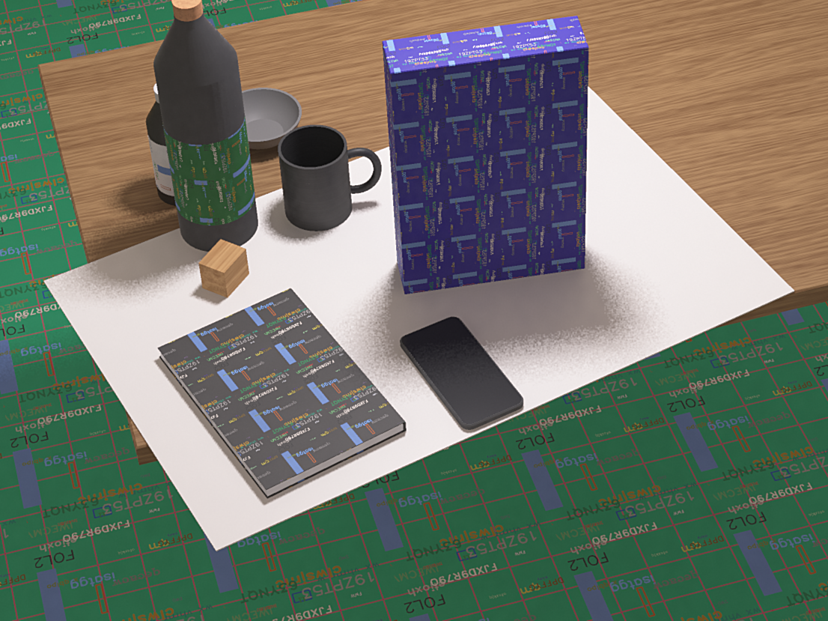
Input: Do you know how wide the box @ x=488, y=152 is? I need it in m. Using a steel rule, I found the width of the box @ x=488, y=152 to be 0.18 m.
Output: 0.18 m.
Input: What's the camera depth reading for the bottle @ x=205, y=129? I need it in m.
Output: 1.96 m.
